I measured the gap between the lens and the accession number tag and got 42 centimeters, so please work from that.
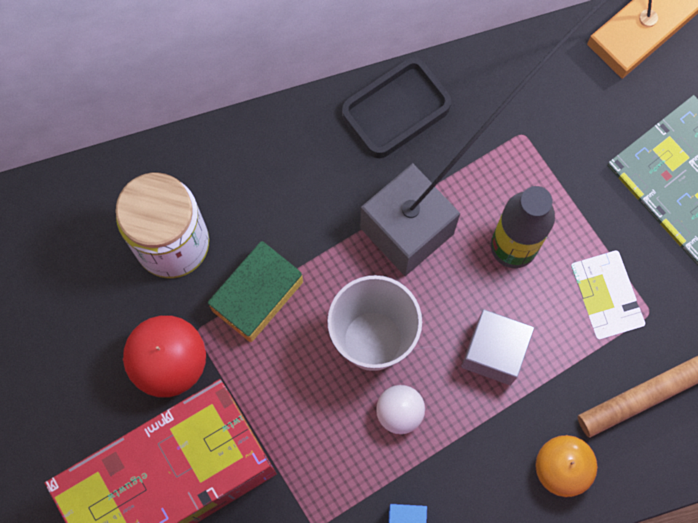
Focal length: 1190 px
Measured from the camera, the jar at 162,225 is 115.6 centimeters away.
